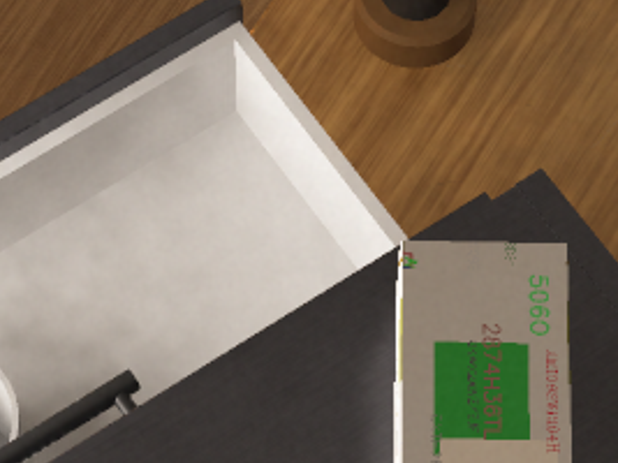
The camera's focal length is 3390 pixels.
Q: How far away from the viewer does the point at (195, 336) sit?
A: 1.74m
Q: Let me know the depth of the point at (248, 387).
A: 1.49m
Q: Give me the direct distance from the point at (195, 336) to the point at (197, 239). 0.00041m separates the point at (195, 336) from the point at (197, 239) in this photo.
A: That 0.00041m doesn't fit this picture. I'd estimate 0.06m.
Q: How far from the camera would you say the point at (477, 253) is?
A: 1.44m
